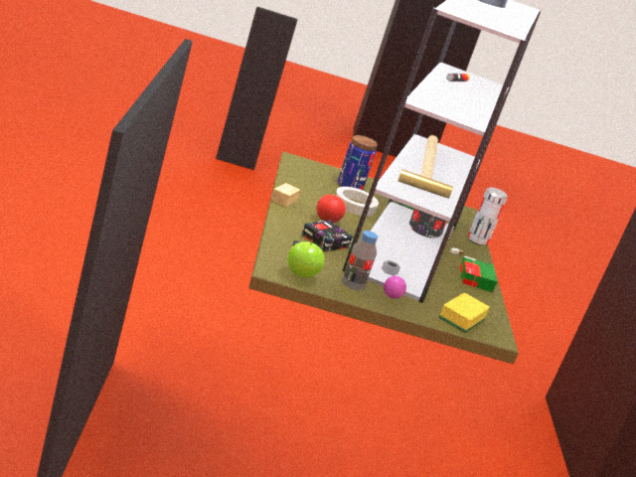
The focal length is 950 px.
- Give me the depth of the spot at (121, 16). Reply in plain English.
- Depth: 6.16m.
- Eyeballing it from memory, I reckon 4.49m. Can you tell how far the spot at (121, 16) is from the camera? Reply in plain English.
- The depth is 6.16m.
